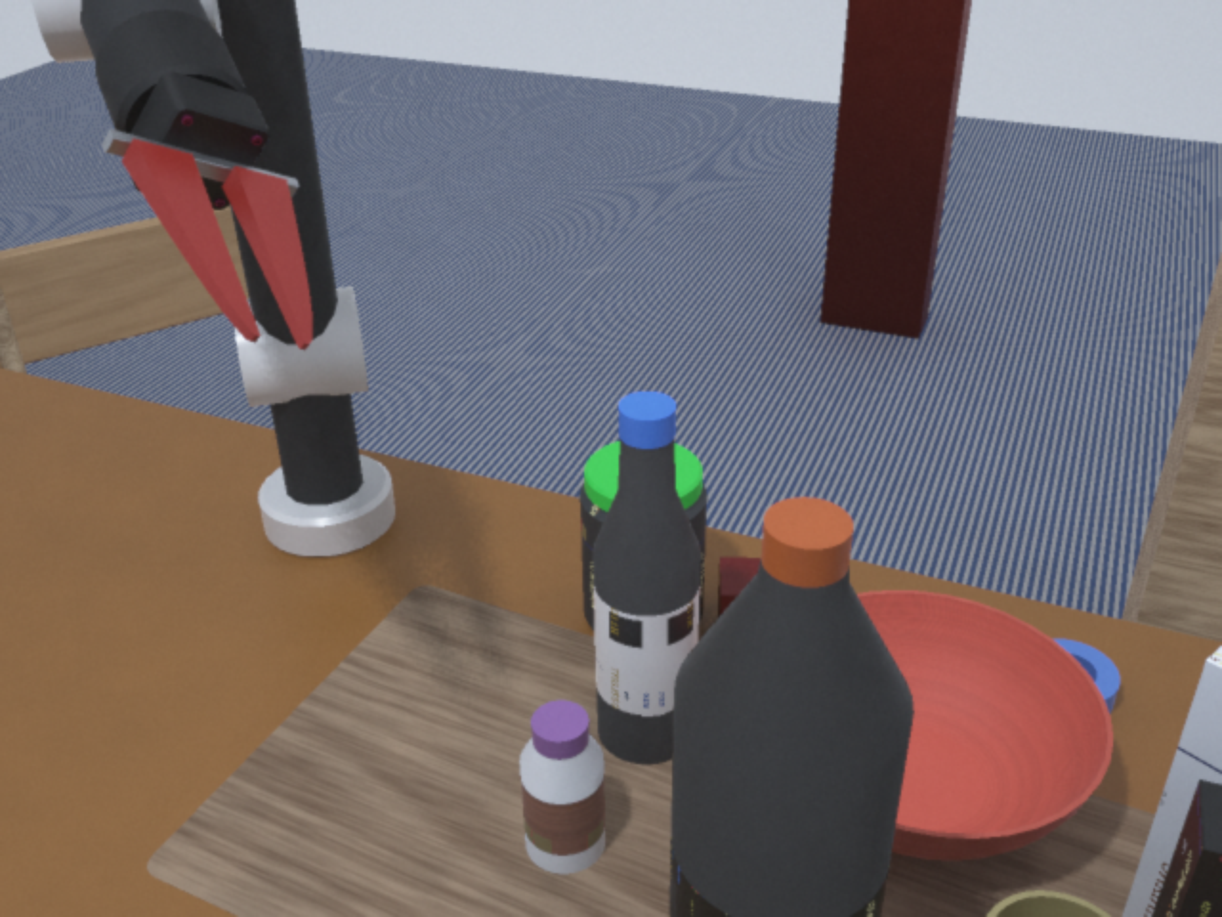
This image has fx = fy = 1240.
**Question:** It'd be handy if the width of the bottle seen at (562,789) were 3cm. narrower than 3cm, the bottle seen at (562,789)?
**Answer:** no

